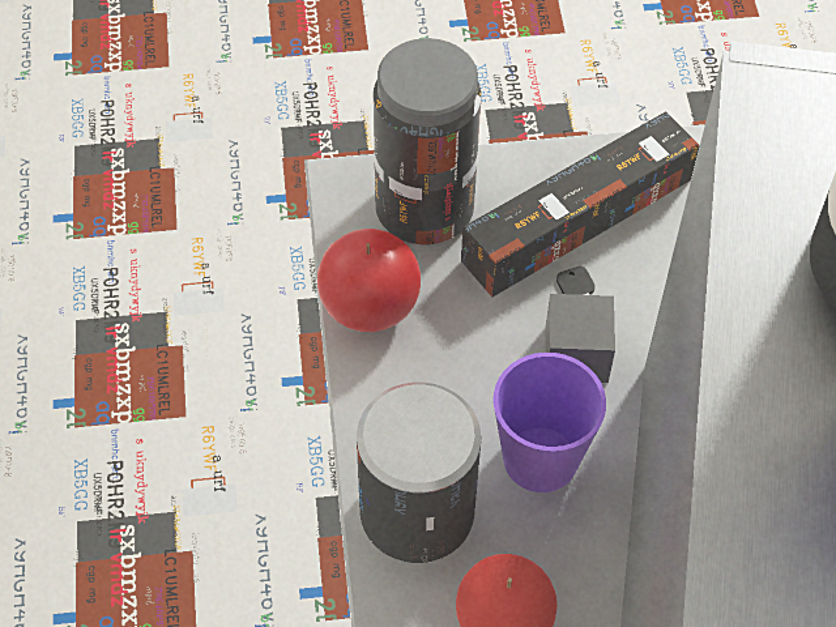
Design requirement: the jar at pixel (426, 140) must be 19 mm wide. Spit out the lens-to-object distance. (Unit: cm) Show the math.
Actual size ≈ 6.9 cm
Endpoints: (374, 141), (477, 141)
Size in the image = 477 − 374 = 103 px
Focal length ≈ 1640 px
Distance = focal length × actual size / size in the image = 1640 × 6.9 / 103 = 109.9 cm
